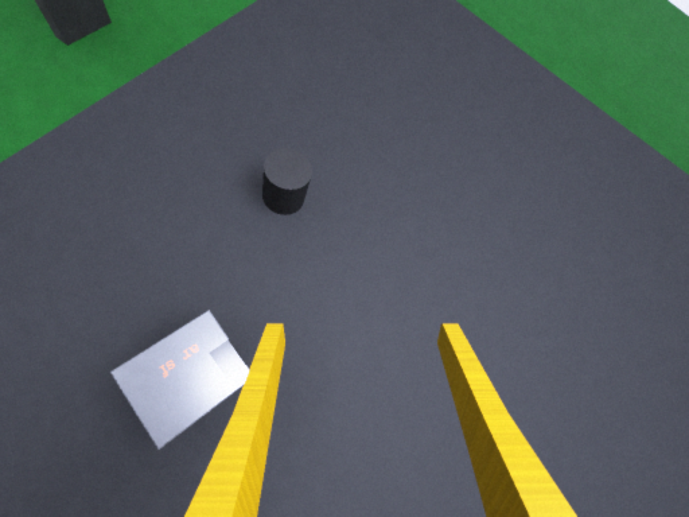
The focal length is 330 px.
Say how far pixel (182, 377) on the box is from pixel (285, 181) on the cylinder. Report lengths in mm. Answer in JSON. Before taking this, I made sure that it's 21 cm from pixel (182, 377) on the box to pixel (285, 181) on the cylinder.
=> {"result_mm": 210}
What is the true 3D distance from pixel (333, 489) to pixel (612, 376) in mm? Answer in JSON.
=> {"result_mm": 409}
